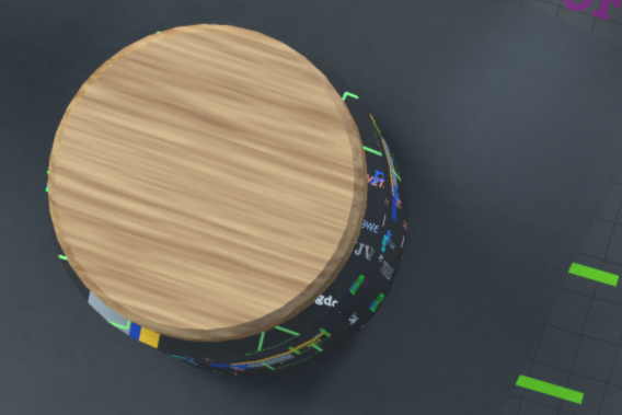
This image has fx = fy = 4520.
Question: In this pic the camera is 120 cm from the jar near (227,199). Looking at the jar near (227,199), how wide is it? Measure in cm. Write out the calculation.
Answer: Distance from the camera ≈ 120.0 cm (given)
Endpoints: (89, 302), (360, 102)
Span in pixels = √((360 − 89)² + (302 − 102)²) = 337 px
True span = distance from the camera × span in pixels ÷ focal length = 120.0 × 337 ÷ 4520 = 8.9 cm
